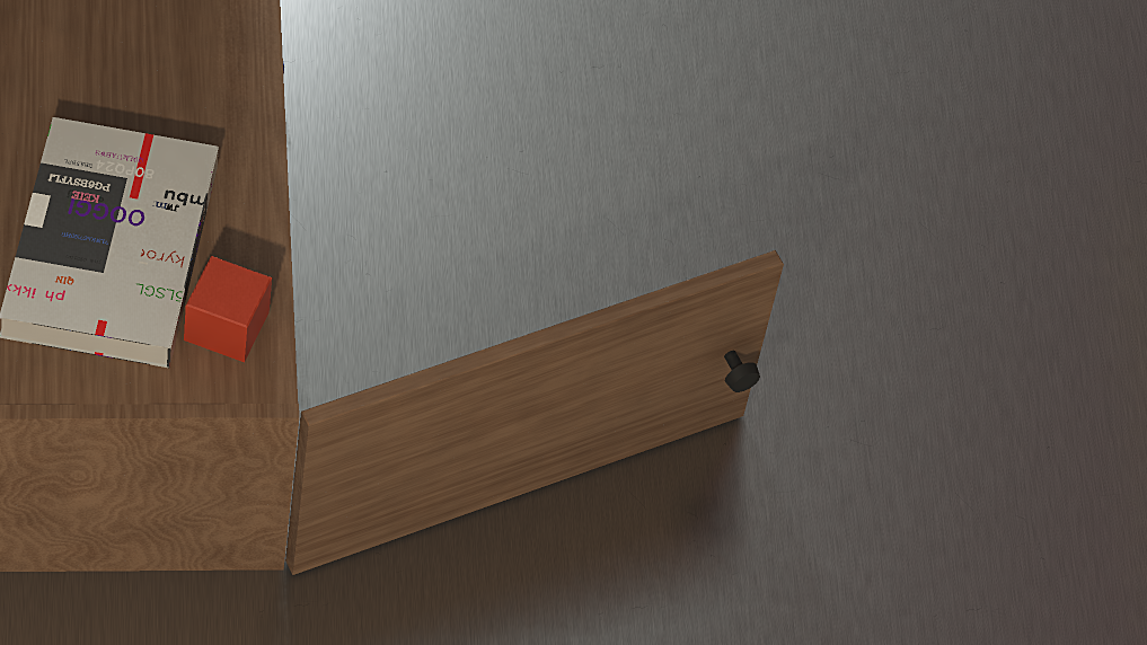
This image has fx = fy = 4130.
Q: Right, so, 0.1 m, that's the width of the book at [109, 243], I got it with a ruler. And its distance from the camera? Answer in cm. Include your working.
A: Real size ≈ 10.0 cm (from the question)
Endpoints: (25, 222), (194, 262)
Apparent size = √((194 - 25)² + (262 - 222)²) = 174 px
Distance from the camera = focal length × real size / apparent size = 4130 × 10.0 / 174 = 237.4 cm
